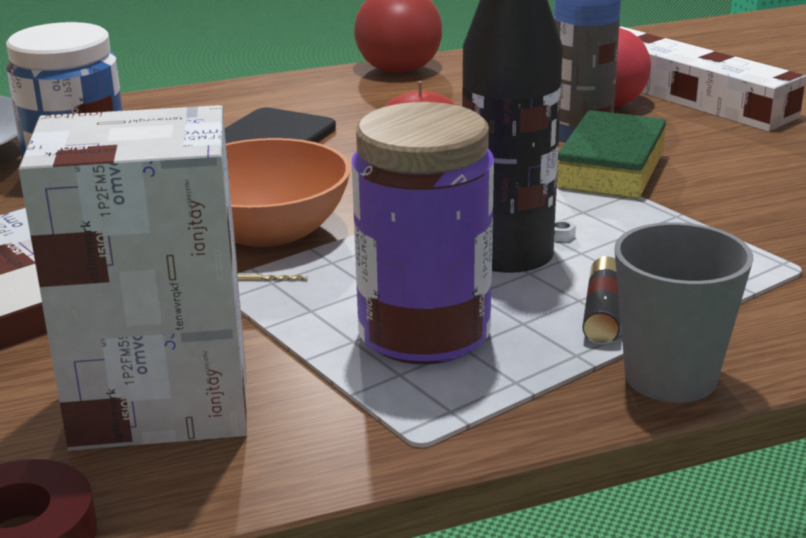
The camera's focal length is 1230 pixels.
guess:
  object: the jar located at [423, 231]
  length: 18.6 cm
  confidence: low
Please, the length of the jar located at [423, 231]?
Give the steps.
Depth: about 67.2 cm
Endpoints: (422, 102), (422, 364)
Size in pixels = 364 - 102 = 262 px
Physical size = depth * size in pixels / focal length = 67.2 * 262 / 1230 = 14.3 cm
